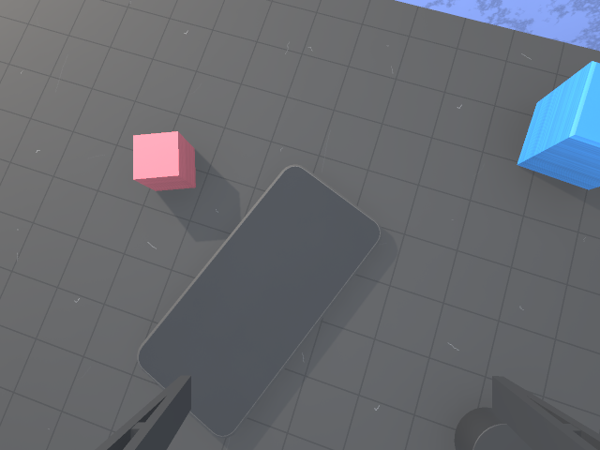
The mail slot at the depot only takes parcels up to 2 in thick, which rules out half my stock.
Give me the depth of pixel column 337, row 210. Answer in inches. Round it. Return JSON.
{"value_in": 8}
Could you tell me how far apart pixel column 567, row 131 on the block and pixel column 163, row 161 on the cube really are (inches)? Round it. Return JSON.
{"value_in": 9}
